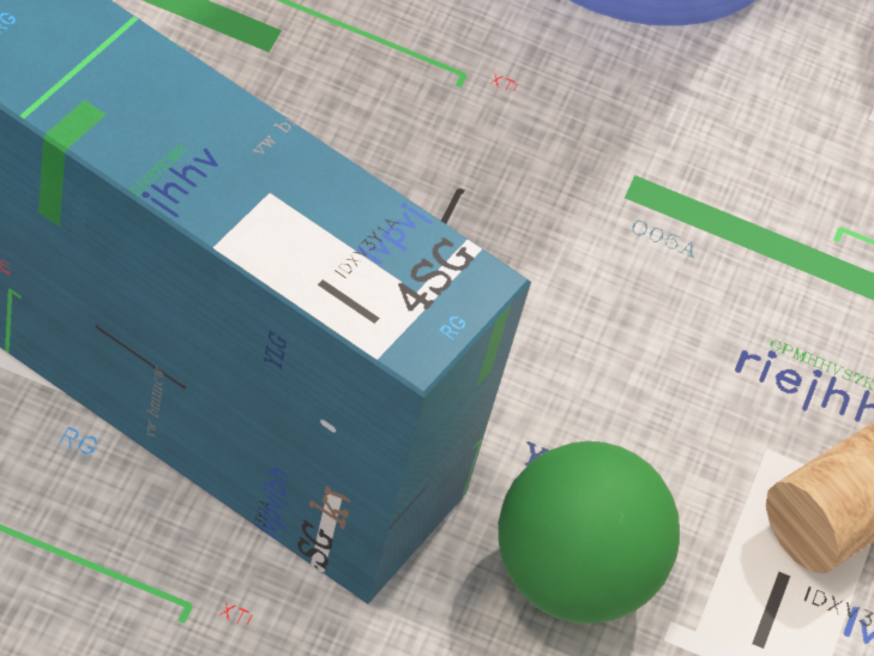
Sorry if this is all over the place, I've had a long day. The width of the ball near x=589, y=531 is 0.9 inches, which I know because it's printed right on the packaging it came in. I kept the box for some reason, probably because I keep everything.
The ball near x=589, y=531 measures 0.9 inches across.
